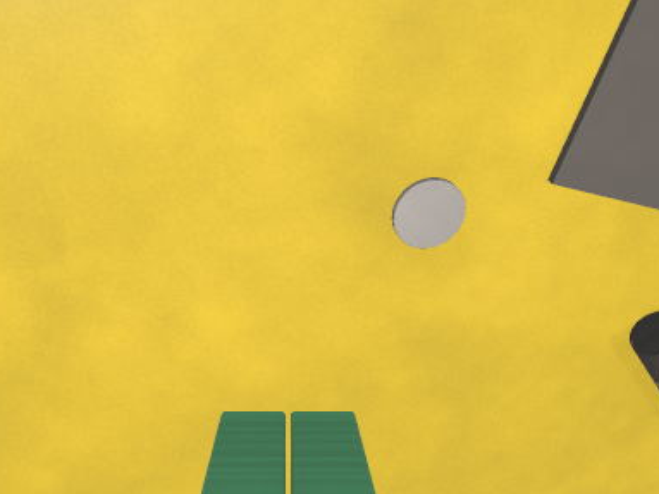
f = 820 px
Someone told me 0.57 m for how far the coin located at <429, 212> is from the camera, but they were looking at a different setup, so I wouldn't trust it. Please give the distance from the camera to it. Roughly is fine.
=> Around 0.23 m.
